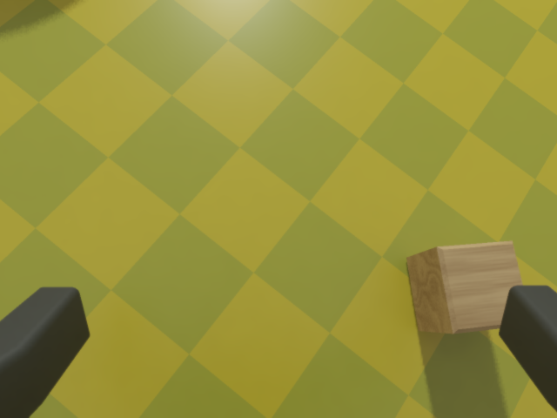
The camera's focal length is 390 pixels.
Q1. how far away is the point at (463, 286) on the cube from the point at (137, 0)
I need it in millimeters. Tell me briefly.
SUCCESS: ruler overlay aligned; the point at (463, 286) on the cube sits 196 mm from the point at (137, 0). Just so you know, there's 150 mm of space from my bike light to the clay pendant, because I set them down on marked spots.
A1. Straight line: 196 mm.

